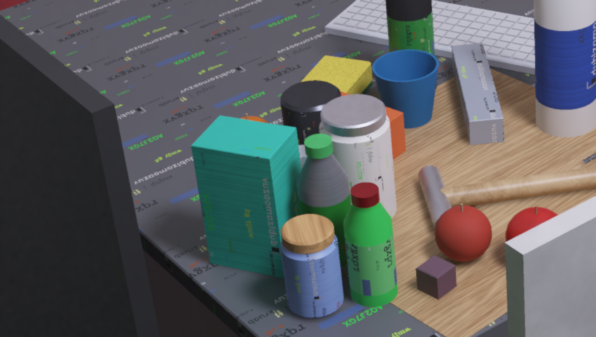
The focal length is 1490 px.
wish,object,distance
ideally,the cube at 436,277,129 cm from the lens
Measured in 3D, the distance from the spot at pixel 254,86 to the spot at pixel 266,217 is 45 cm.
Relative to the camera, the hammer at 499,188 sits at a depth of 174 cm.
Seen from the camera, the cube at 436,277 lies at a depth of 159 cm.
